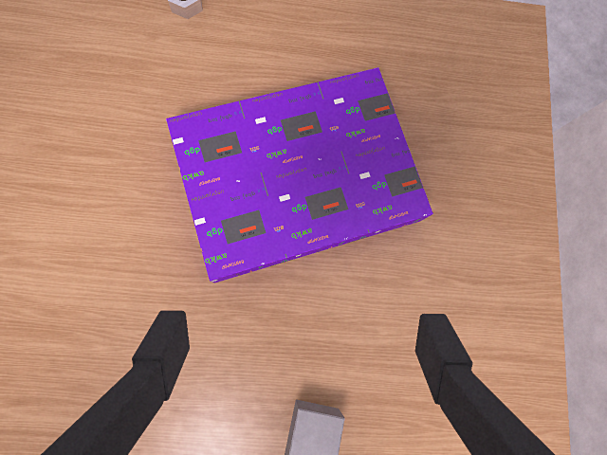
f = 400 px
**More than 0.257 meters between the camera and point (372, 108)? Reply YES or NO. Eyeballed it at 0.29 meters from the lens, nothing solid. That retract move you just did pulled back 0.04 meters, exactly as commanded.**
YES

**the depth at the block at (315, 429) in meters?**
0.322 meters

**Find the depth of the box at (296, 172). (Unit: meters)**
0.364 meters

